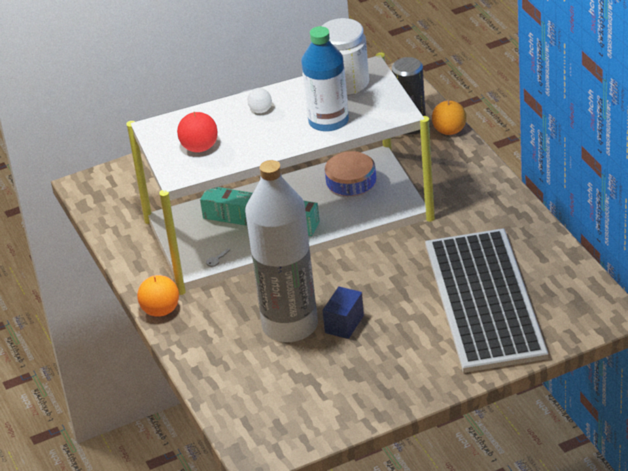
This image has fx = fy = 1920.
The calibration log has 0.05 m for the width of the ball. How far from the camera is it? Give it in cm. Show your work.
Actual span = 5.0 cm (given)
Opposite edges: (247, 100), (271, 100)
Span in the image = 271 - 247 = 24 px
Distance = focal length * actual span / span in the image = 1920 * 5.0 / 24 = 400.0 cm
